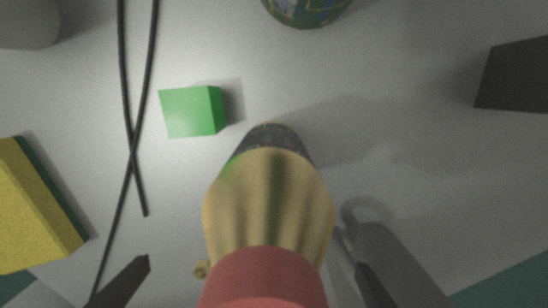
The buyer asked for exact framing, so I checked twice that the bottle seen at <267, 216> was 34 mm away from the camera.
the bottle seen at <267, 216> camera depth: 34 mm
